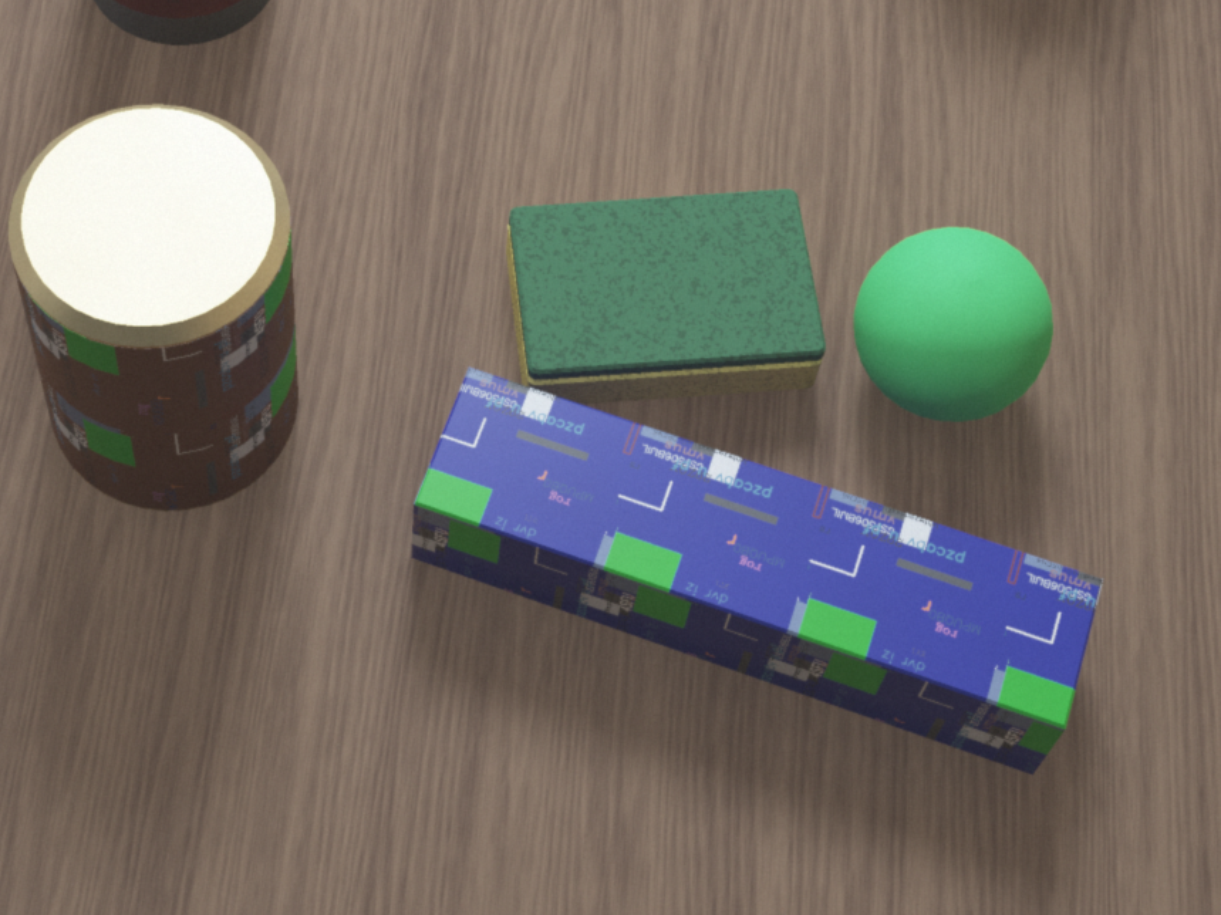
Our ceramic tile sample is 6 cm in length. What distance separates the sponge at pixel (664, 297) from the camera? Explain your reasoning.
True span ≈ 8.9 cm
Opposite edges: (514, 307), (813, 287)
Span in pixels = sqrt((813 - 514)^2 + (307 - 287)^2) = 300 px
Focal length ≈ 2540 px
Depth = focal length * true span / span in pixels = 2540 * 8.9 / 300 = 75.4 cm
